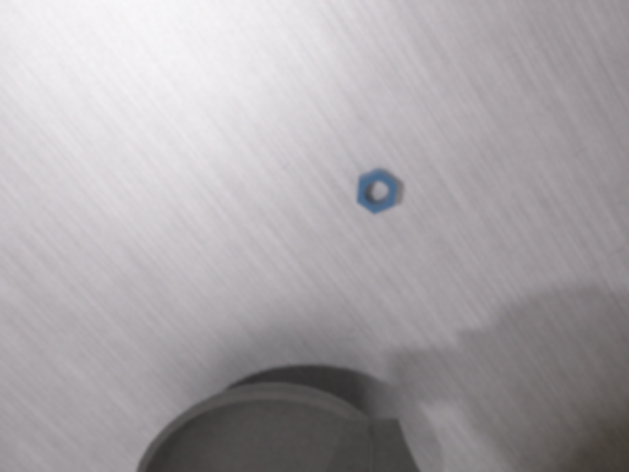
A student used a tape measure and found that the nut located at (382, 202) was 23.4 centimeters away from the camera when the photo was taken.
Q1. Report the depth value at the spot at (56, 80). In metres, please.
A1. 0.231

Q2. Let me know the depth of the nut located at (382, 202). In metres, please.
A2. 0.234

